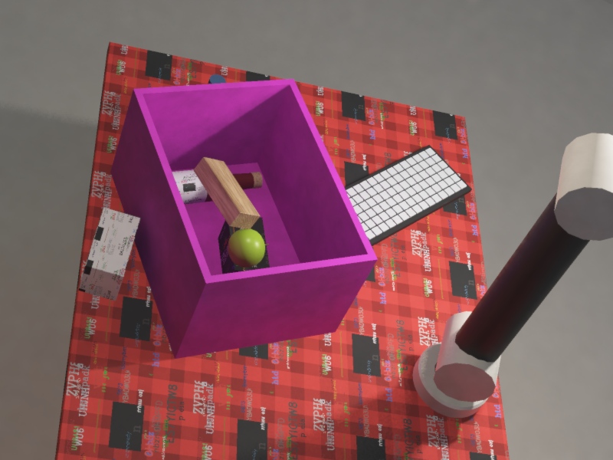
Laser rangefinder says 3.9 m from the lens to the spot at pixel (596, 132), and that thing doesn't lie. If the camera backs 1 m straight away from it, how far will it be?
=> 4.9 m
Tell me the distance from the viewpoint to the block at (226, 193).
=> 1.97 m
